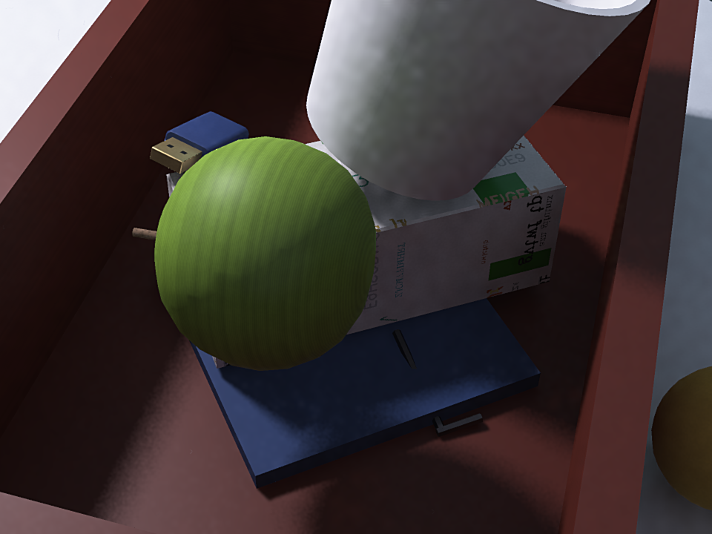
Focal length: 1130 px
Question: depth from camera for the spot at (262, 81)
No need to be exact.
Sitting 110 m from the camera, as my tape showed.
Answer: Roughly 0.48 m. The 110 m figure must have the wrong number or unit.

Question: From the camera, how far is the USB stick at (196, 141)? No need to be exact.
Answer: Approx. 0.37 m.

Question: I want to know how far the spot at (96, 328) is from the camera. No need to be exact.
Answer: Approx. 0.39 m.

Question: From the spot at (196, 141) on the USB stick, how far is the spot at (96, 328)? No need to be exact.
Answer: Approx. 0.08 m.

